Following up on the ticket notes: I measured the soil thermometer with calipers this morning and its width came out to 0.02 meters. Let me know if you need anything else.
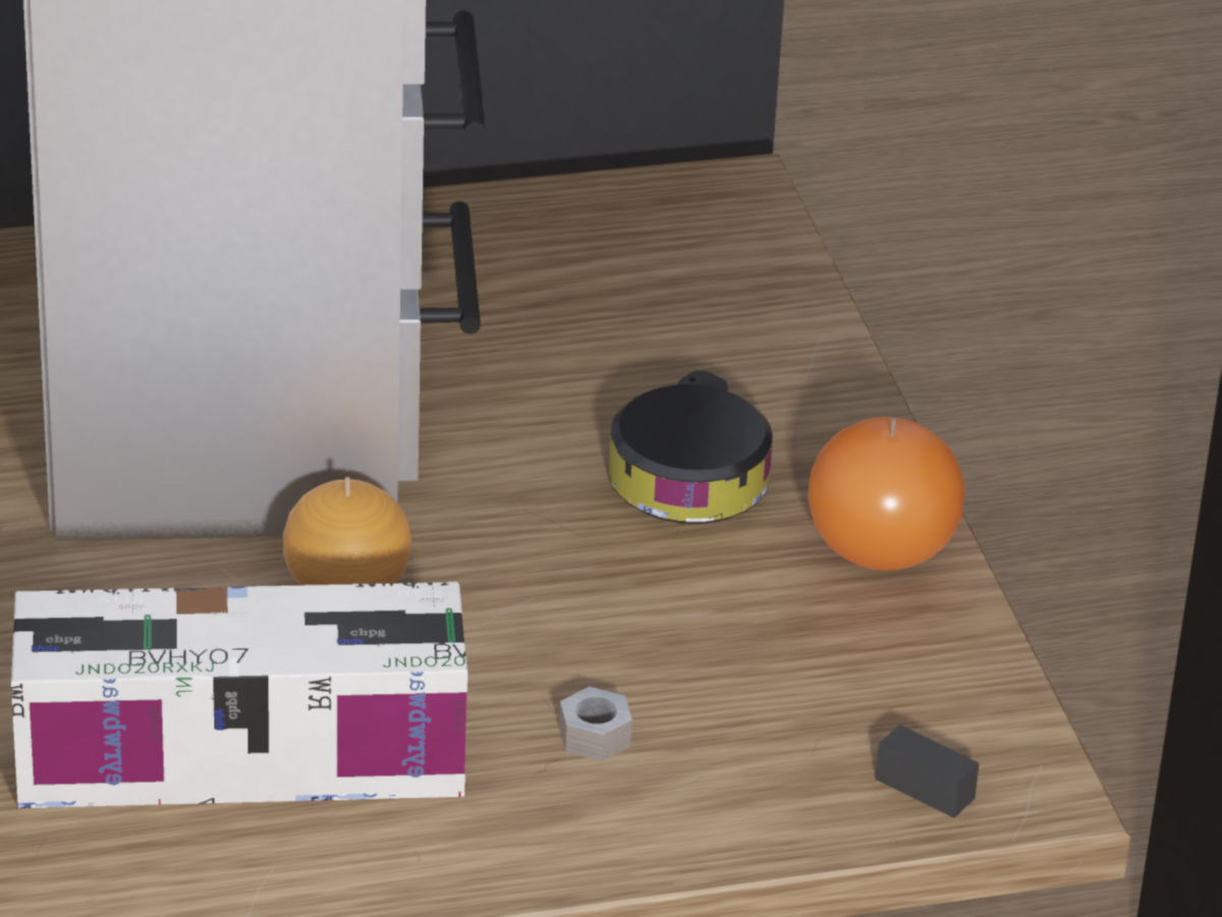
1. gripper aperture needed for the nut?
roughly 0.03 meters
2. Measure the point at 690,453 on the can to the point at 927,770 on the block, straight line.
roughly 0.26 meters
